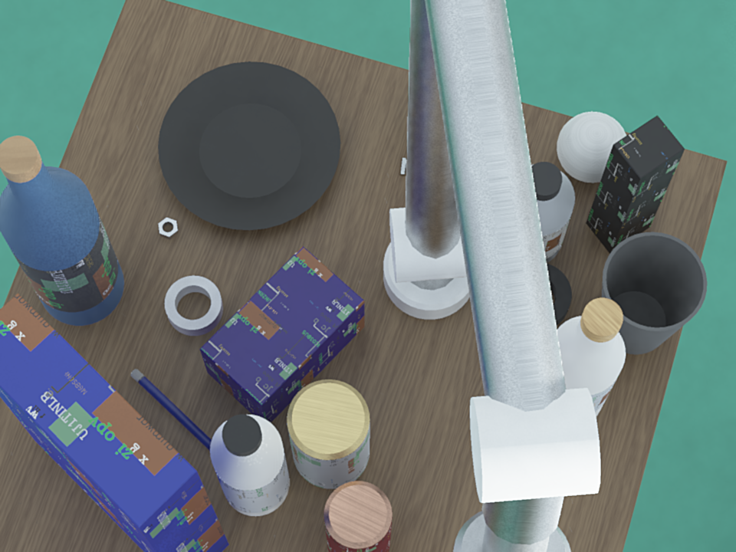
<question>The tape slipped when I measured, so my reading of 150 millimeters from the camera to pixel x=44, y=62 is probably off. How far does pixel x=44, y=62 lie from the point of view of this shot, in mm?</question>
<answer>2498 millimeters</answer>
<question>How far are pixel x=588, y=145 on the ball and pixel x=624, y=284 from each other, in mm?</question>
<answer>126 millimeters</answer>
